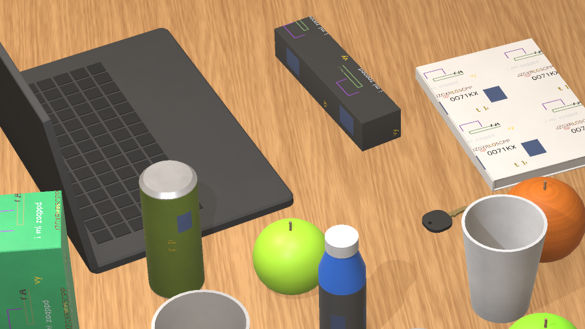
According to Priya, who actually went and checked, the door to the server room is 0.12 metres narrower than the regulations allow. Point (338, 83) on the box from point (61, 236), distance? 0.49 metres
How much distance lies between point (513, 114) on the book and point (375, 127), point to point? 0.15 metres
